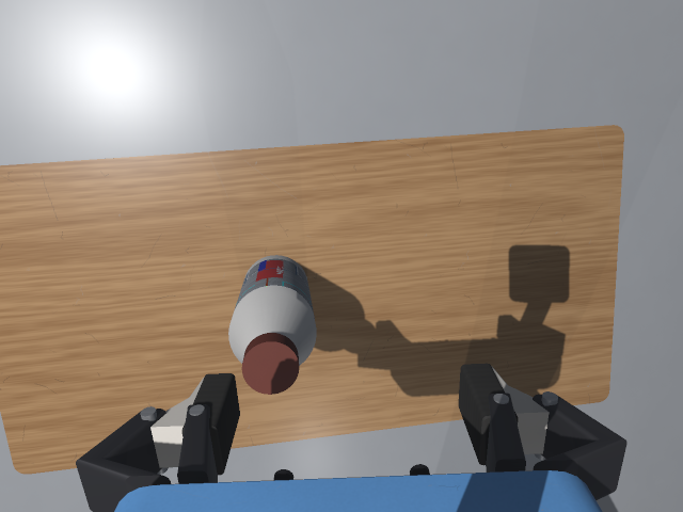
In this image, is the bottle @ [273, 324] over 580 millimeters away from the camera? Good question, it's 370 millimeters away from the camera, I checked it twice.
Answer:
No.
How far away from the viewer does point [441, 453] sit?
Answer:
Around 629 millimeters.
